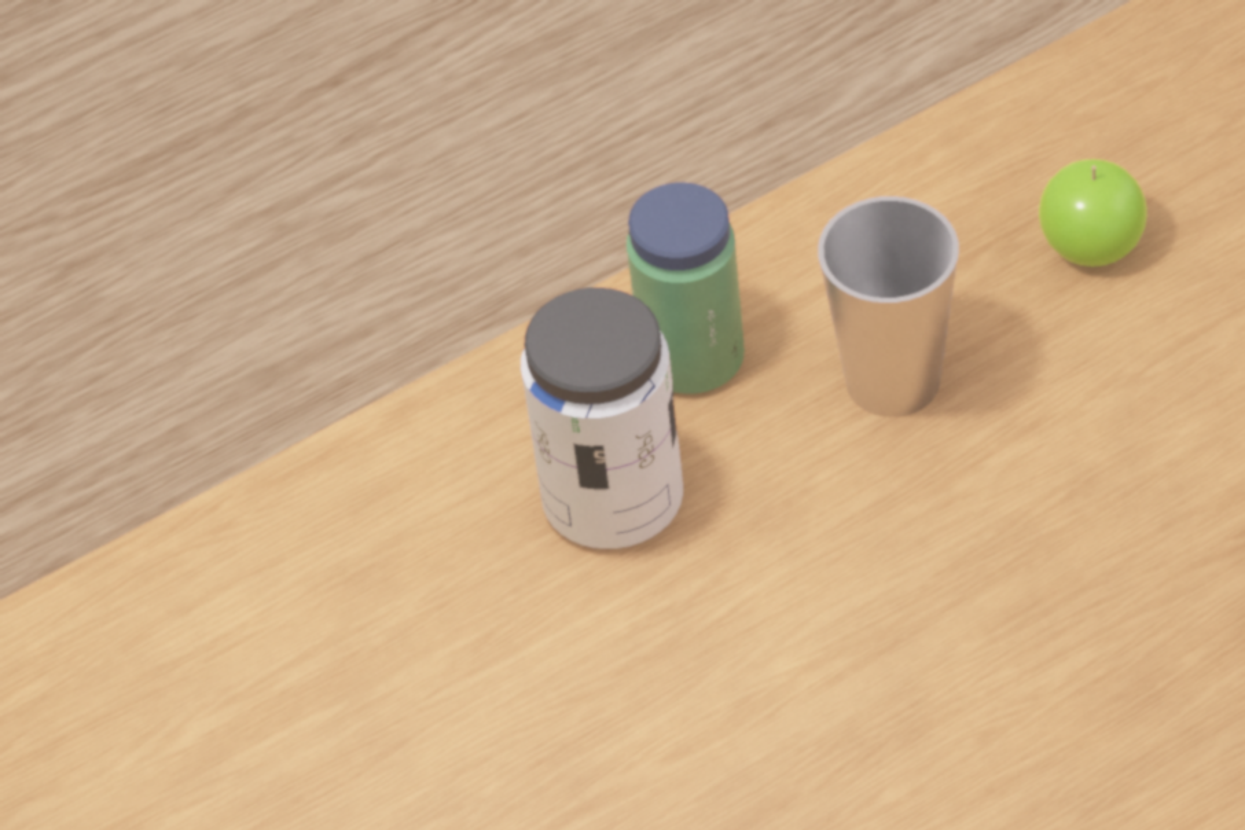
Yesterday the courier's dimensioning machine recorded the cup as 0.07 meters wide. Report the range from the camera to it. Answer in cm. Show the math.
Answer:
Real span ≈ 7.0 cm (your figure)
Edges: (827, 297), (949, 314)
Span in pixels = √((949 − 827)² + (314 − 297)²) = 123 px
Focal length ≈ 3980 px
Depth = focal length × real span / span in pixels = 3980 × 7.0 / 123 = 226.5 cm
